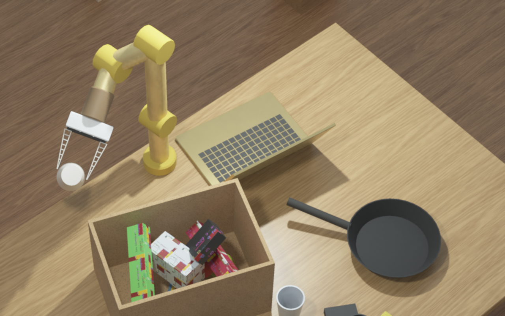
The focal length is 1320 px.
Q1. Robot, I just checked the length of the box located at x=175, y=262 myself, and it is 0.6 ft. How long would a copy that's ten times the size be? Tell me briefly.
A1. That comes to 6 ft.

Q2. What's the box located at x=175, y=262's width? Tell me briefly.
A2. The span of the box located at x=175, y=262 from edge to edge is 0.4 ft.

